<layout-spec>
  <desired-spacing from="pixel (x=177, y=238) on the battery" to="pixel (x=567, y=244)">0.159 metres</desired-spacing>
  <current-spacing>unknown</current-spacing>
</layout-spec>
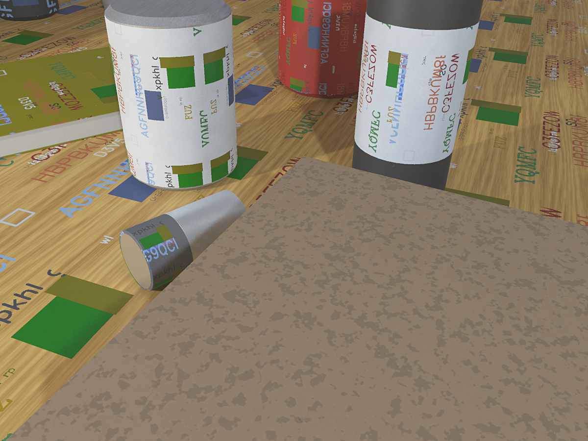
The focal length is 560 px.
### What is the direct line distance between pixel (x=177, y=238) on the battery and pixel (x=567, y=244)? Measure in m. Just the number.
0.173

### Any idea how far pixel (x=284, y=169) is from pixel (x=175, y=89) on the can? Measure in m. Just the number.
0.102

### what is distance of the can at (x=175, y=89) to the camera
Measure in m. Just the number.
0.323

